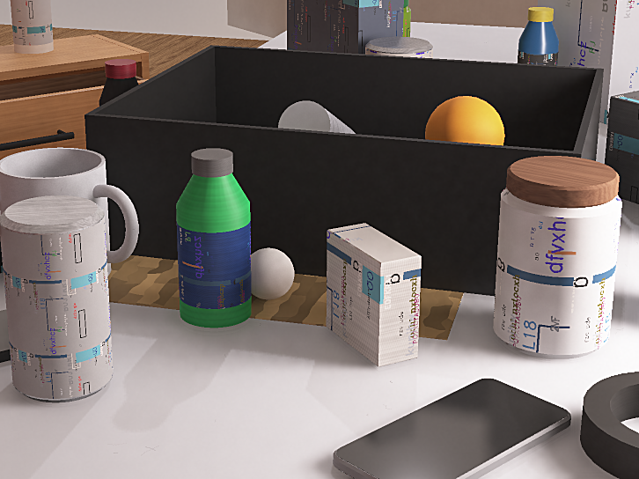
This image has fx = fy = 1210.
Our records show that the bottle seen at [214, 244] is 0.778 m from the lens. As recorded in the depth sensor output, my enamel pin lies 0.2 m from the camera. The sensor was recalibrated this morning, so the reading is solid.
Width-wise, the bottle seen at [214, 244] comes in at 0.047 m.
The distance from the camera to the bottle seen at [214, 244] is 0.778 m.
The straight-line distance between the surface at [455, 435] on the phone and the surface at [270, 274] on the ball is 0.212 m.
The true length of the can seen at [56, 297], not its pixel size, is 0.12 m.
